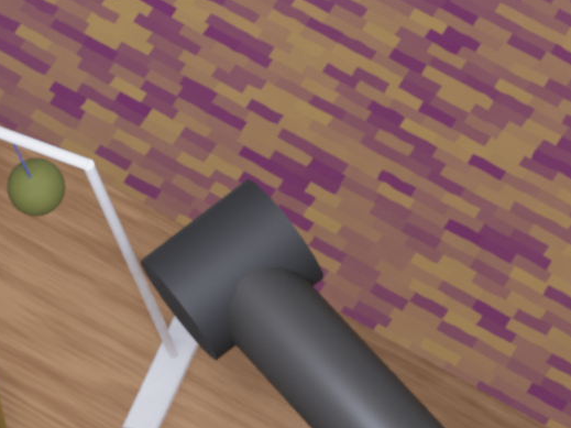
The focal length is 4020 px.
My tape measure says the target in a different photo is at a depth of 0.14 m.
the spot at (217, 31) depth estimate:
4.72 m.
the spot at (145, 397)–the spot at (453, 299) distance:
1.01 m.
